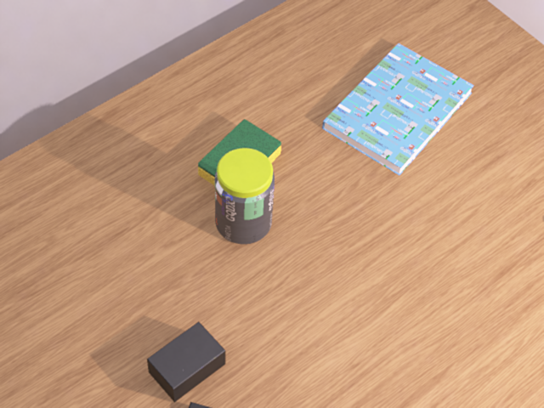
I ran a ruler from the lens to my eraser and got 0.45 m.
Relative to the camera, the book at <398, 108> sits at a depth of 1.54 m.
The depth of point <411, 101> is 1.55 m.
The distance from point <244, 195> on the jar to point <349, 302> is 0.2 m.
